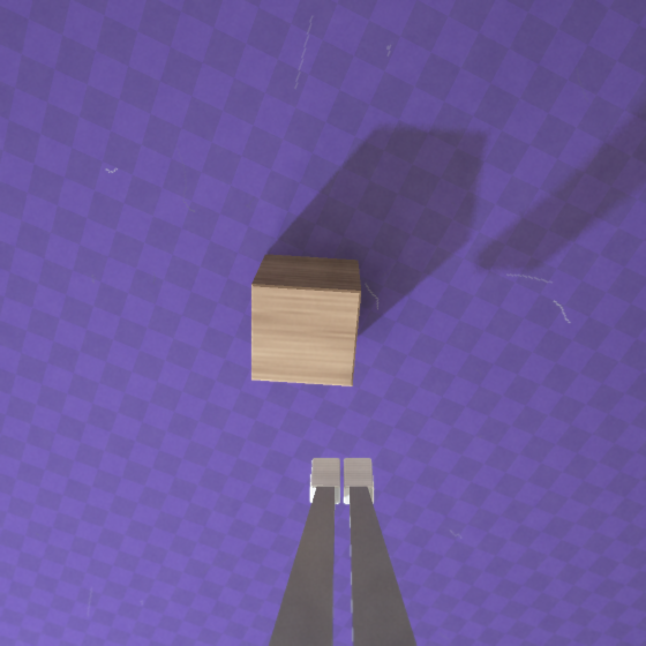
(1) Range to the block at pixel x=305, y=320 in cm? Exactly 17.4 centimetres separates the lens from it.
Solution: Using the given value, 17.4 centimetres.
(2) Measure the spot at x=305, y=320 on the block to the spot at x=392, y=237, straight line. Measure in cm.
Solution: It comes to 5 centimetres.
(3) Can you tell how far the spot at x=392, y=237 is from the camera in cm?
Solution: The camera is 19.8 centimetres from the spot at x=392, y=237.
